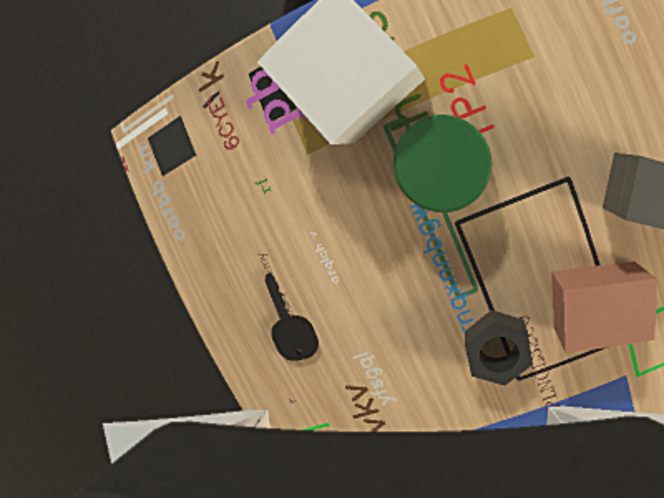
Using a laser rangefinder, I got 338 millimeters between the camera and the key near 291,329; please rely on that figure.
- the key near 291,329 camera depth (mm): 338
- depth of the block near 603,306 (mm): 239
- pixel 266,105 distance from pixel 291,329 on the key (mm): 161
